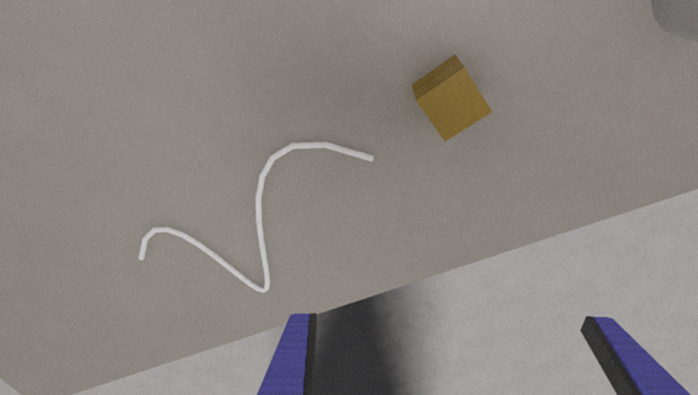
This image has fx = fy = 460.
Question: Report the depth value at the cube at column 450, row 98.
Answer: ~307 millimeters

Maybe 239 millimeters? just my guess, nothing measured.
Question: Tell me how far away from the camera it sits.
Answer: ~307 millimeters

